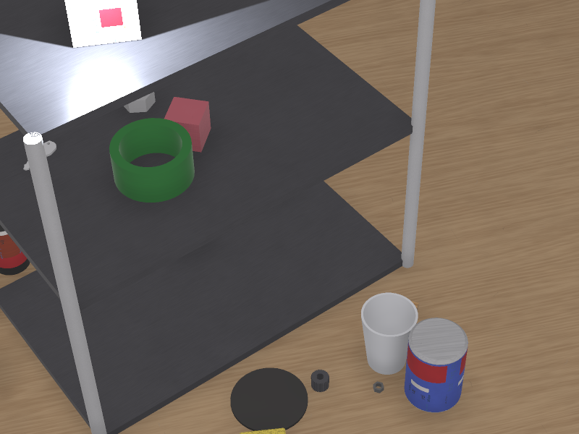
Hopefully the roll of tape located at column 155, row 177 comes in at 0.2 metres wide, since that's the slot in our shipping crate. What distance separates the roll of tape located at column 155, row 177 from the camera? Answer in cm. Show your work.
Actual span ≈ 9.7 cm
Edge pixels: (111, 164), (193, 155)
Span in pixels = √((193 − 111)² + (164 − 155)²) = 82 px
Focal length ≈ 1230 px
Depth = focal length × actual span / span in pixels = 1230 × 9.7 / 82 = 145.5 cm
